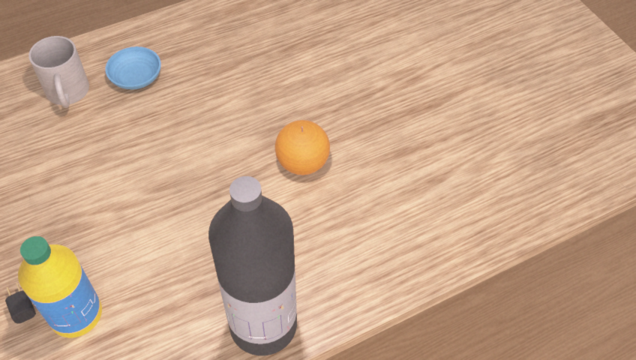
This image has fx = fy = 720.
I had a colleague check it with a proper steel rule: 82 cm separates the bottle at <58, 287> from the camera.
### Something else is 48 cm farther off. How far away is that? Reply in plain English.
That comes to 130 cm.

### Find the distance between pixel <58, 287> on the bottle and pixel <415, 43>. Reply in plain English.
70.5 cm

